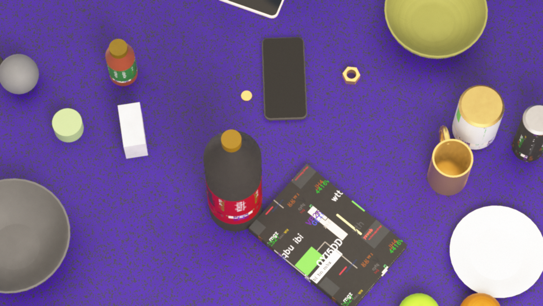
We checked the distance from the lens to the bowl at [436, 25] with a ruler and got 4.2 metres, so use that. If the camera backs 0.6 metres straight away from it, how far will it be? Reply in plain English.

That comes to 4.8 metres.

